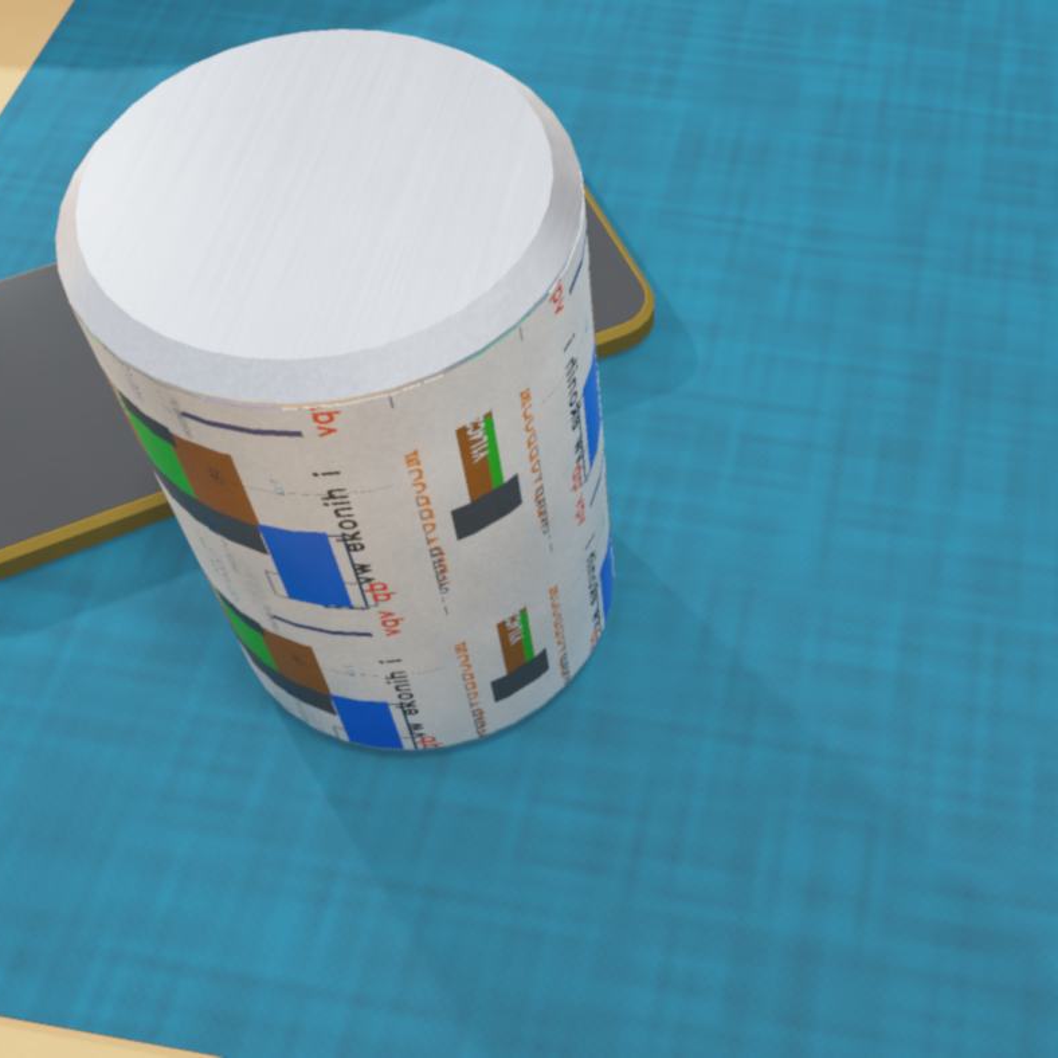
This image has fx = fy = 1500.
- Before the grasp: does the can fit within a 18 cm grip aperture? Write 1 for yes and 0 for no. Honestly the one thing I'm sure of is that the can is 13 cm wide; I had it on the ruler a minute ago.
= 1.
